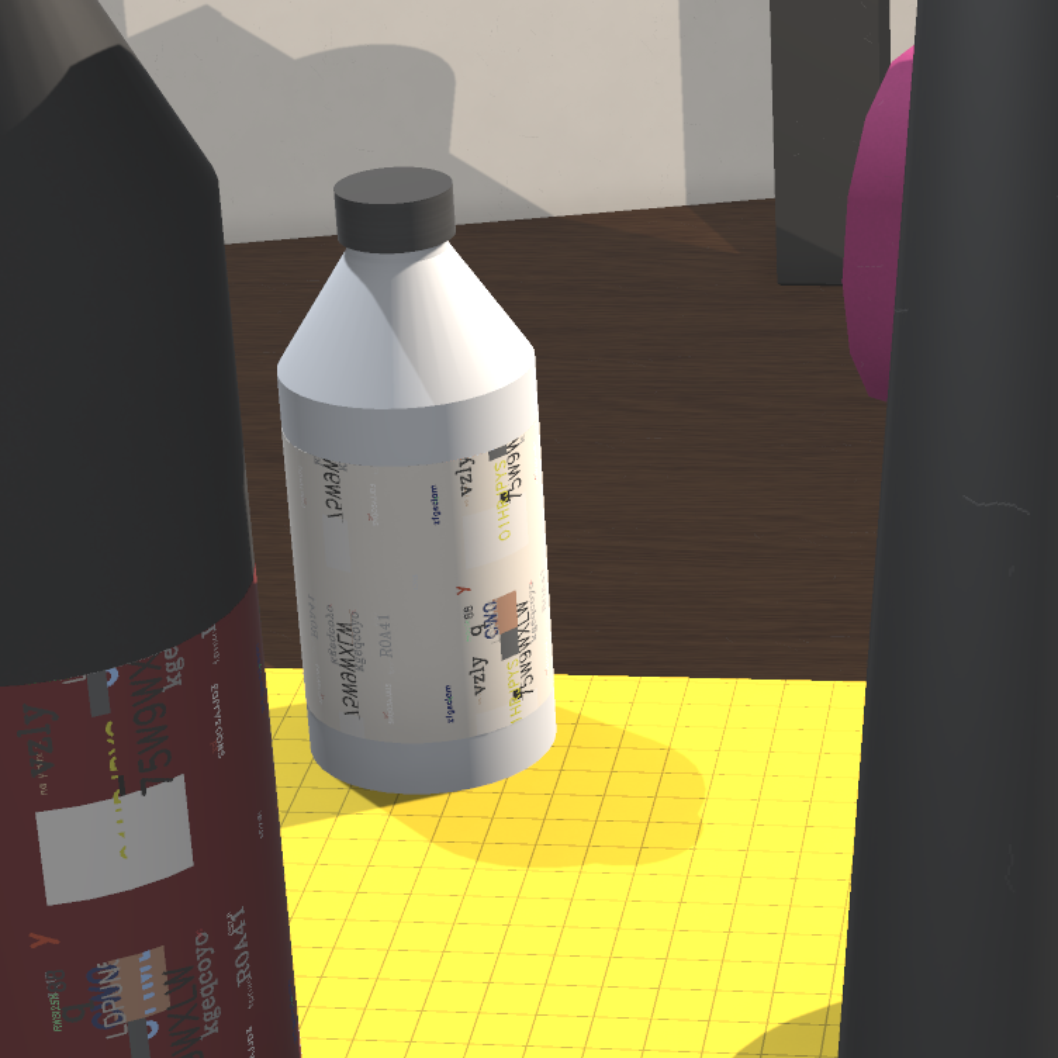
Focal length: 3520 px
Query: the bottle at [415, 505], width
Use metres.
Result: 0.065
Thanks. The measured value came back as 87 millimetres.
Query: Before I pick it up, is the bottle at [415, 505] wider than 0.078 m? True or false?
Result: true
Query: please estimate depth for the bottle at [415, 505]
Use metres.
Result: 1.184
